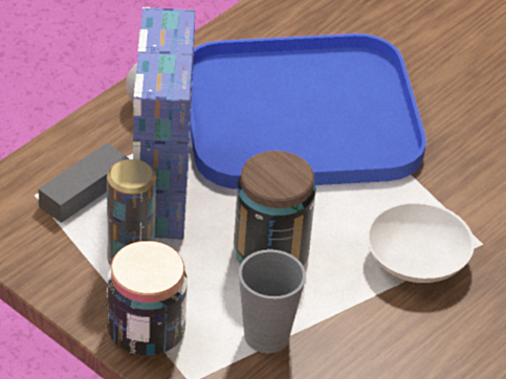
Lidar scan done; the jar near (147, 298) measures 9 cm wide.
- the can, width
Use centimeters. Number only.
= 6
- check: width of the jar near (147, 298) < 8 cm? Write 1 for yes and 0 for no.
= 0
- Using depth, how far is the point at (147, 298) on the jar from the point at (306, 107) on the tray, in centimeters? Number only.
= 50
